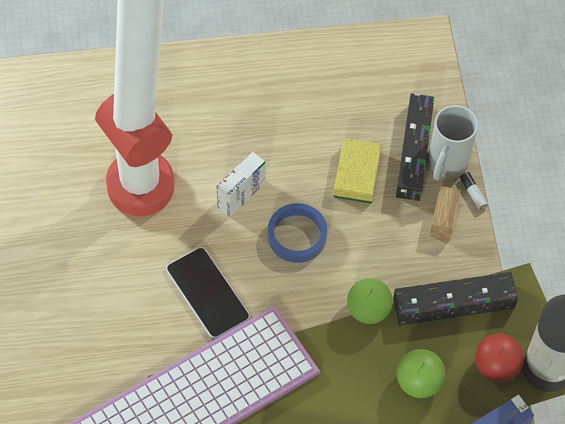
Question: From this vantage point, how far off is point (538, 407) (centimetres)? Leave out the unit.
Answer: 329

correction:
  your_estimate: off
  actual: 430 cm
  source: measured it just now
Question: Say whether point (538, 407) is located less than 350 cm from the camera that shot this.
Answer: no

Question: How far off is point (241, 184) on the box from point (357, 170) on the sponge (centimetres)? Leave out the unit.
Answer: 26

